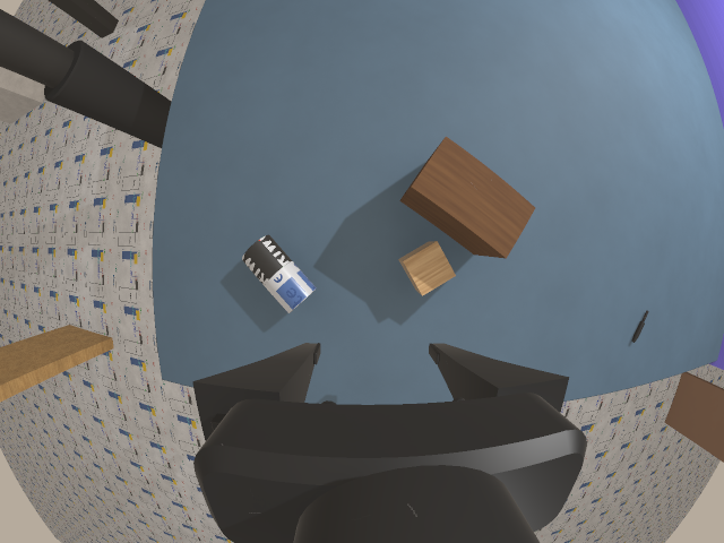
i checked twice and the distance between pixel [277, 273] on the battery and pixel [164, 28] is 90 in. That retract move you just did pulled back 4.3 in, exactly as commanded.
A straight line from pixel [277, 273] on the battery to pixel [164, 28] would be 90 in long.
